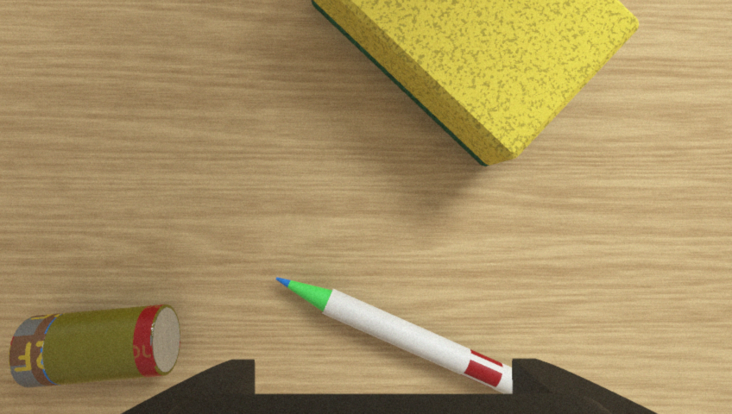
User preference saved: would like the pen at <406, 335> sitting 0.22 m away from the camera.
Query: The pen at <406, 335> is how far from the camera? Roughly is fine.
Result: 0.18 m.
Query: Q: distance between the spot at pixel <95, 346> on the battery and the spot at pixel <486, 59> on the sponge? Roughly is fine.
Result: 0.17 m.
